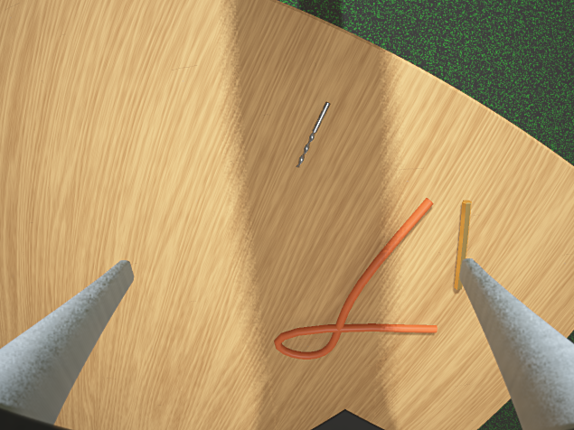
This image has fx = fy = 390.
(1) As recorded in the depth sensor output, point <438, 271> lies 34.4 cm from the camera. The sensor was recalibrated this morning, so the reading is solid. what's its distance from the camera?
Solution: 34.4 cm.
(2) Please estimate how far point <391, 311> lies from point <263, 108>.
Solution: 22.5 cm.
